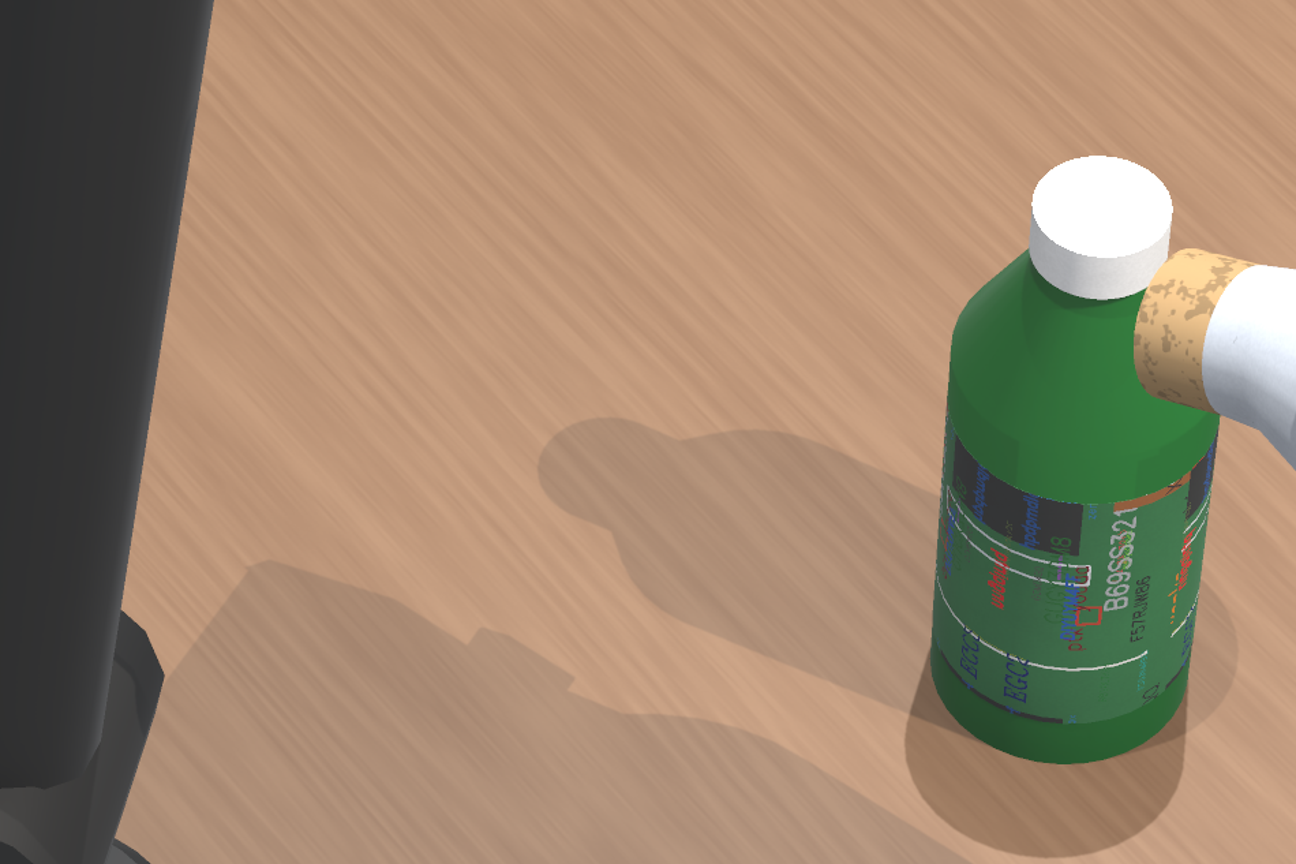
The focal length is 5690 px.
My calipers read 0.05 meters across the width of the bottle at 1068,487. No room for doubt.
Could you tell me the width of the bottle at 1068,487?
0.05 meters
